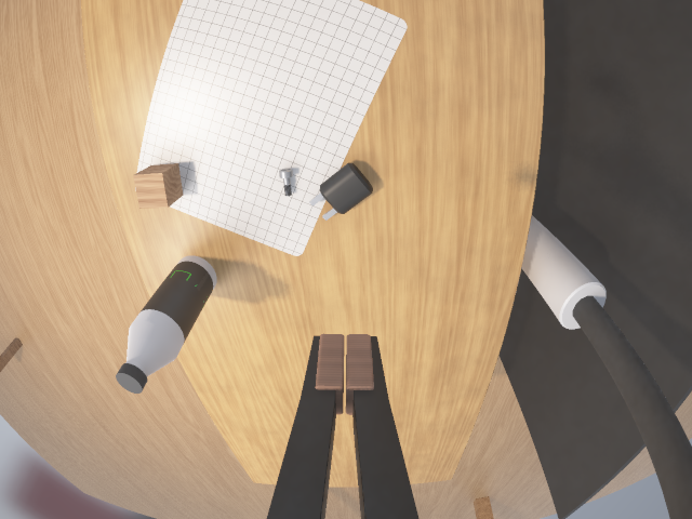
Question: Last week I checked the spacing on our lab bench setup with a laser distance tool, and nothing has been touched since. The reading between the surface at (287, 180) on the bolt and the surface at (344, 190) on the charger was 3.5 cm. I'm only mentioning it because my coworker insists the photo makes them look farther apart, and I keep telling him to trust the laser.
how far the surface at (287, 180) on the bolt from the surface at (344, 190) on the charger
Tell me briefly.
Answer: 3.5 cm

